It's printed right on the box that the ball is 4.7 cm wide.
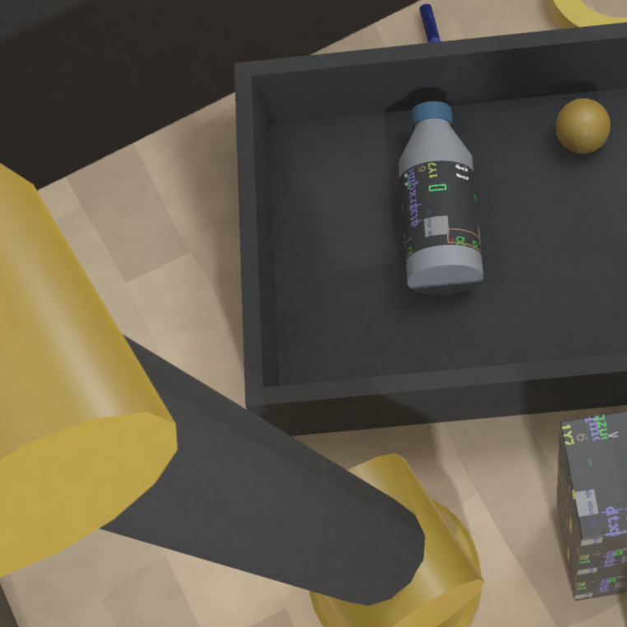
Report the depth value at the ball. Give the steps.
Real size ≈ 4.7 cm (given)
Edge pixels: (556, 125), (610, 125)
Size in the image = 610 - 556 = 54 px
Focal length ≈ 1470 px
Depth = focal length * real size / size in the image = 1470 * 4.7 / 54 = 127.9 cm
